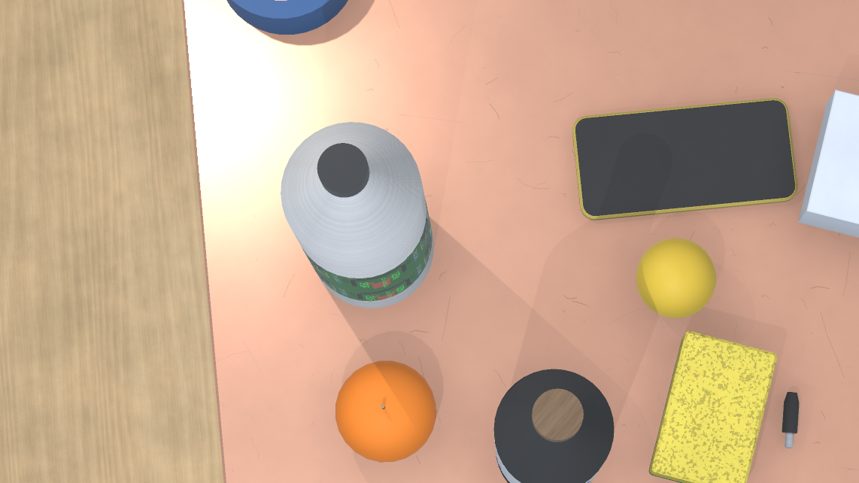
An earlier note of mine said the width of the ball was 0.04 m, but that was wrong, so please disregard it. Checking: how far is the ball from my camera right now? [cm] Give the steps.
Real span ≈ 5.6 cm
Endpoints: (635, 277), (715, 277)
Span in the image = 715 - 635 = 80 px
Focal length ≈ 2340 px
Depth = focal length × real span / span in the image = 2340 × 5.6 / 80 = 163.8 cm
